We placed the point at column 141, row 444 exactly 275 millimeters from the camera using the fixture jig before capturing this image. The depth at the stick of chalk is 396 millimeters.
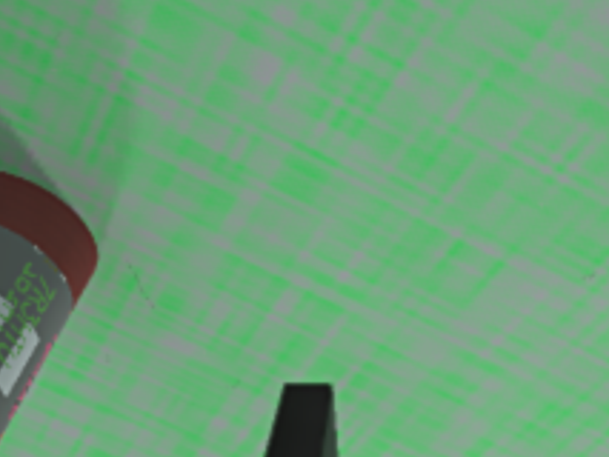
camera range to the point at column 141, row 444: 275 millimeters
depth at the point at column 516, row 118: 181 millimeters
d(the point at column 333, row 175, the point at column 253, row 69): 23 millimeters
